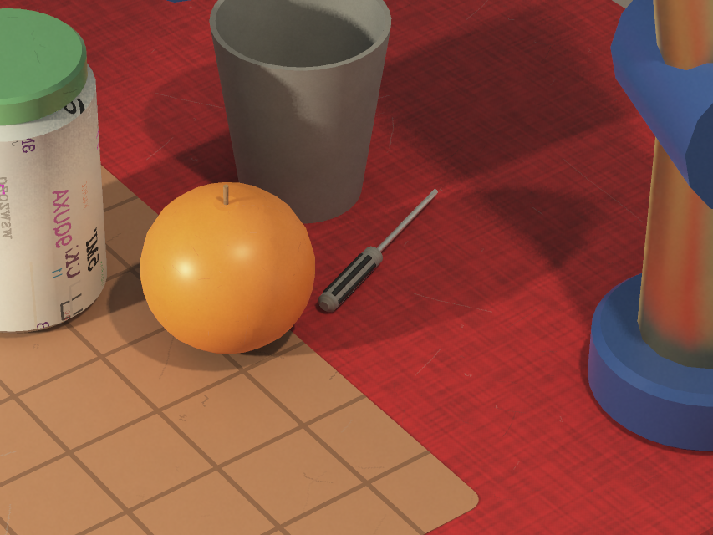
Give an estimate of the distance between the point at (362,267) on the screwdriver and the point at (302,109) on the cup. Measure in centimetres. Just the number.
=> 8.4
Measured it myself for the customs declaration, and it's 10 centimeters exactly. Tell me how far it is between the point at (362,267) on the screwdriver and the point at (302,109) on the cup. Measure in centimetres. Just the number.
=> 10
